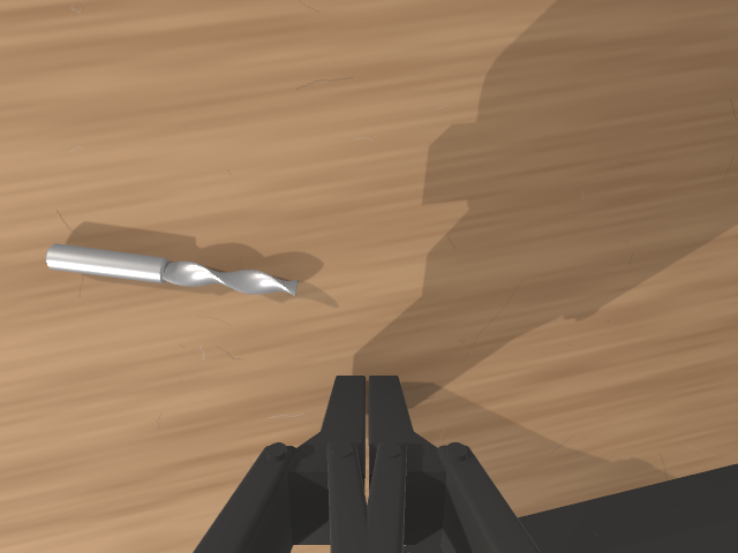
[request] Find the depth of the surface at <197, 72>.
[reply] 11 centimetres
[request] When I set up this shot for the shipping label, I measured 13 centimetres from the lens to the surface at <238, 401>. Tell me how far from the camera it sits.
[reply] 13 centimetres
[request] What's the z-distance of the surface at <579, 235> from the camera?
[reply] 13.3 centimetres
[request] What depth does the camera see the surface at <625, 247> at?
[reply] 13.5 centimetres
